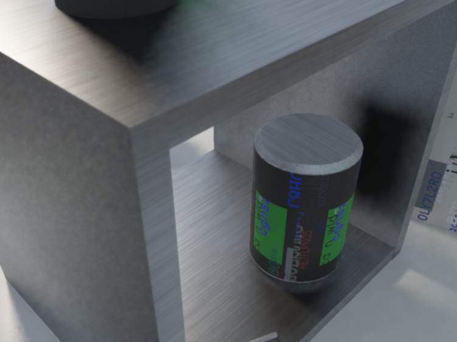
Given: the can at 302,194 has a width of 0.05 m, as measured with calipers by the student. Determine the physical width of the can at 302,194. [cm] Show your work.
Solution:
Real size: about 5.0 cm, as given
So the width is 5.0 cm.
